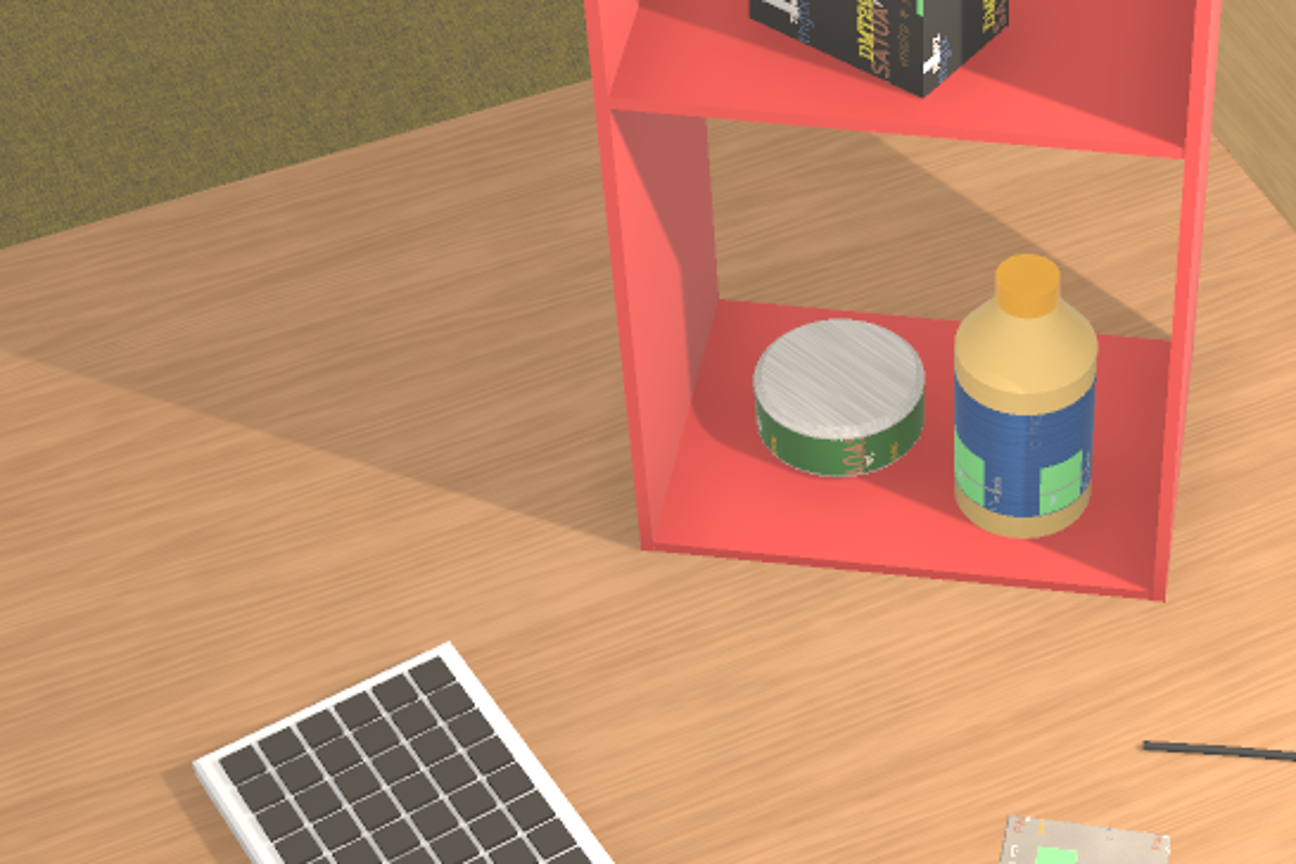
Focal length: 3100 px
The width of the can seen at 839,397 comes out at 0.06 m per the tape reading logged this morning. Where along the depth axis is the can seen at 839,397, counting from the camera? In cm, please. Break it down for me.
Physical size = 6.0 cm (given)
Opposite edges: (756, 397), (924, 397)
Size in pixels = 924 - 756 = 168 px
Distance from the camera = focal length * physical size / size in pixels = 3100 * 6.0 / 168 = 110.7 cm
